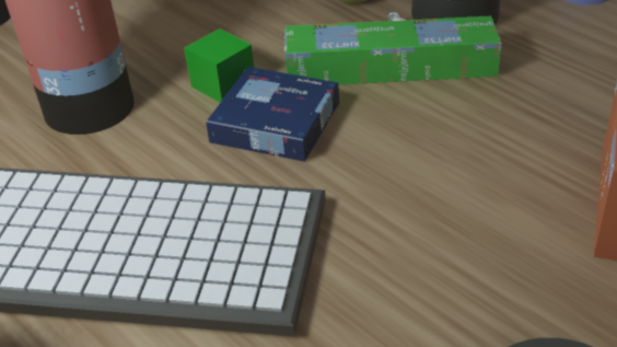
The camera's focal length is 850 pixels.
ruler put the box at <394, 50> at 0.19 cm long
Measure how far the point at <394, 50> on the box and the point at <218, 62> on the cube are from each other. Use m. 0.152 meters.
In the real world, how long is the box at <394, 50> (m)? Roughly 0.189 meters. The 0.19 cm figure must have the wrong number or unit.
